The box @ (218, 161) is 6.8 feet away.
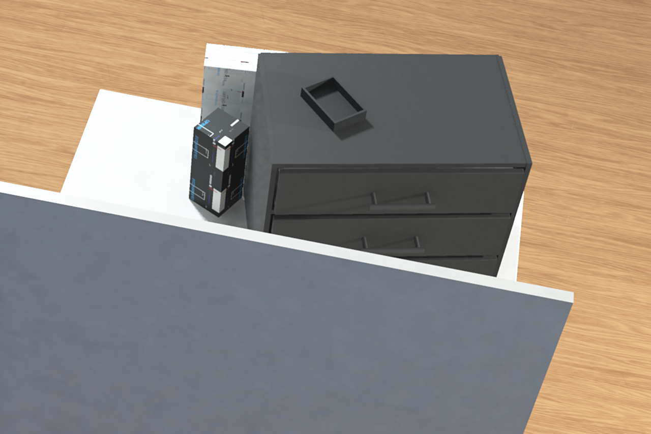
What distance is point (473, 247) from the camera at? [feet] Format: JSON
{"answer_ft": 6.6}
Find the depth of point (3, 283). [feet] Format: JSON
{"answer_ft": 5.8}
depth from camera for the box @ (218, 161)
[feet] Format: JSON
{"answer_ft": 6.8}
